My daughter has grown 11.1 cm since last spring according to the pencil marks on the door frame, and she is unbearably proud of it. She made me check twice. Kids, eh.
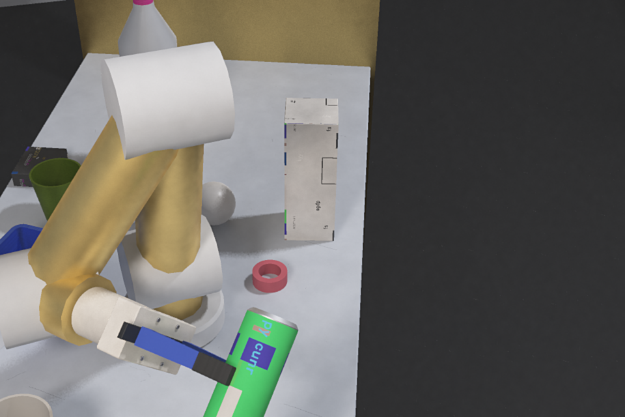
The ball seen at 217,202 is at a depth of 130.5 cm.
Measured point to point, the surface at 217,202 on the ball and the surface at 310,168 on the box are 15.9 cm apart.
